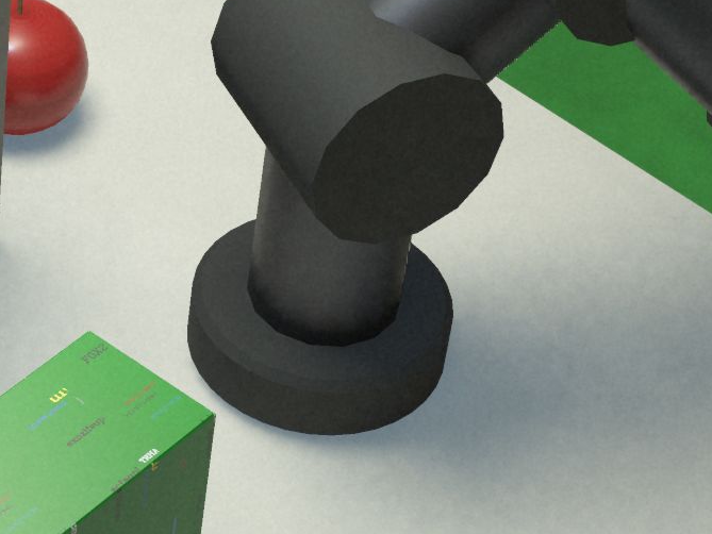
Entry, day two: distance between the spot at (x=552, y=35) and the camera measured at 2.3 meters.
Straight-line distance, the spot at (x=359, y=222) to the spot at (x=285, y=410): 0.1 meters.
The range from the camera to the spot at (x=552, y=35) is 2.3 meters.
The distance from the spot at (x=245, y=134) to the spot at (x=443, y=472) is 0.2 meters.
